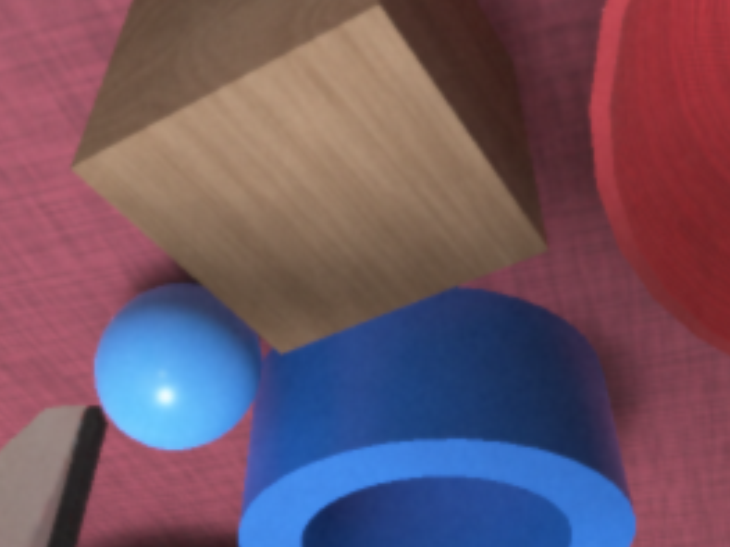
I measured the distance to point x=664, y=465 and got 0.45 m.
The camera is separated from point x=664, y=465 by 0.45 m.
